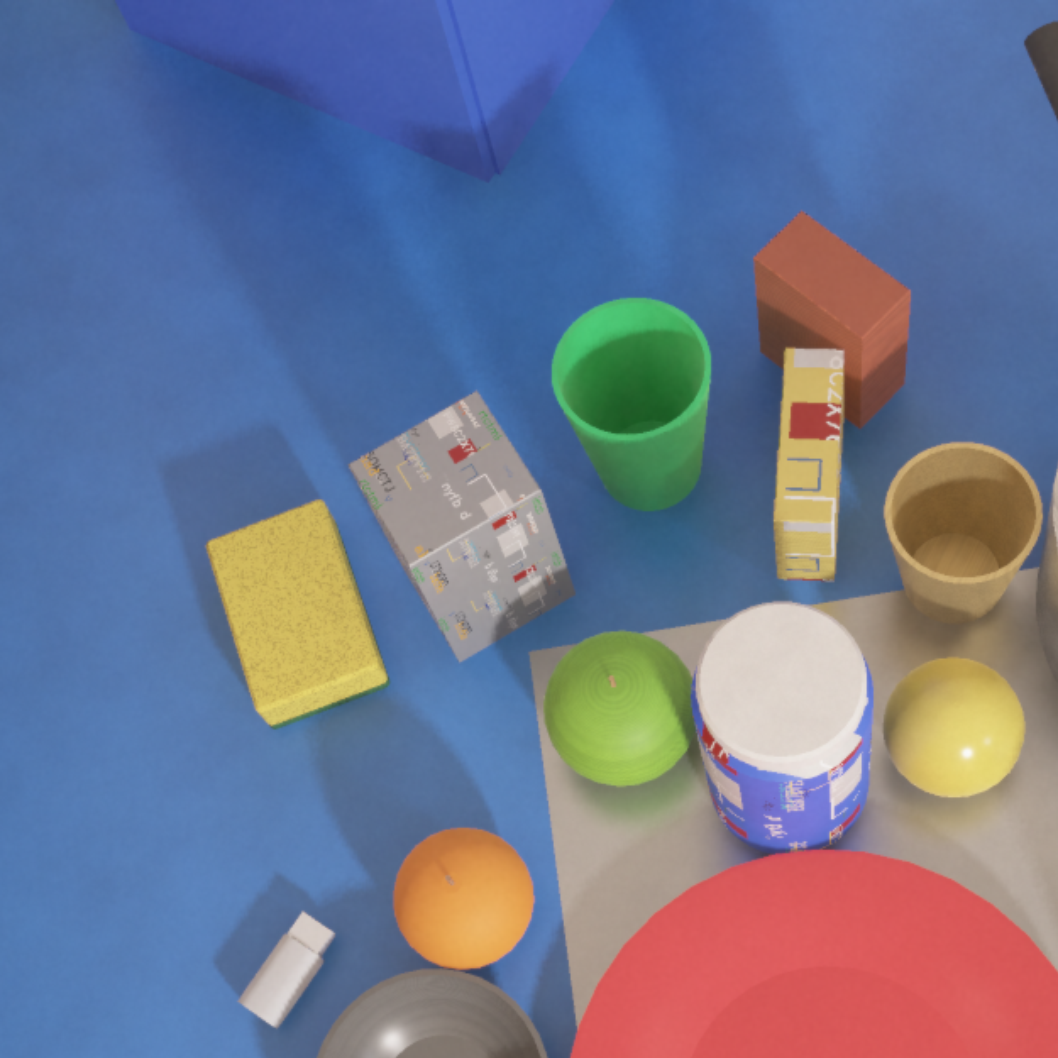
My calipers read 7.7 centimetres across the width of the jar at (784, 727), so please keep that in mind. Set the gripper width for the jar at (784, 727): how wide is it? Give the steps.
Actual span = 7.7 cm (from the question)
No estimate is needed, so the answer is 7.7 cm.
